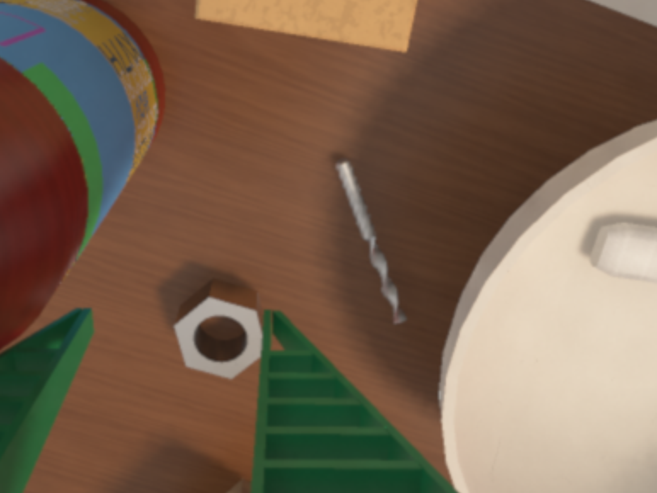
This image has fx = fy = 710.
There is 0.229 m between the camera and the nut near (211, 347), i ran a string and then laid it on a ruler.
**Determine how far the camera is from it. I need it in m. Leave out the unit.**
0.229

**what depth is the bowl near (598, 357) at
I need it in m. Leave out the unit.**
0.241

